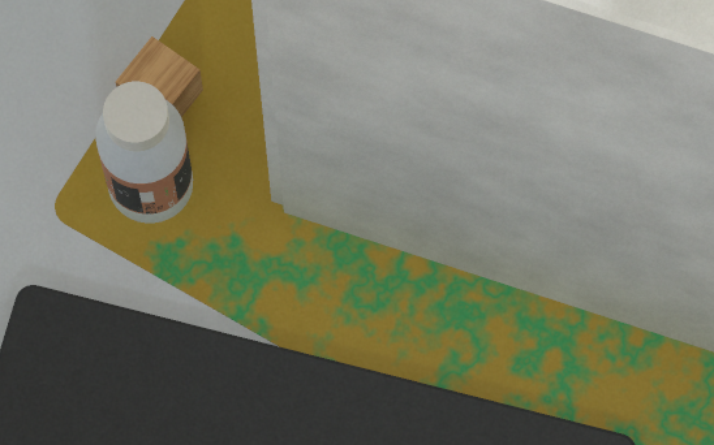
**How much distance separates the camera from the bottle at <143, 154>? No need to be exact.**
1.47 meters

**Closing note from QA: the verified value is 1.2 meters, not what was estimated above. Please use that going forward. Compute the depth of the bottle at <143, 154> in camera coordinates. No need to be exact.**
1.2 meters

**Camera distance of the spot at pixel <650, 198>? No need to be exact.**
1.1 meters

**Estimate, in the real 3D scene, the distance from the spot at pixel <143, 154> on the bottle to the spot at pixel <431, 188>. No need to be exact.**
0.11 meters

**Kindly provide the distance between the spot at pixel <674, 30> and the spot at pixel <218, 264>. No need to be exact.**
0.34 meters

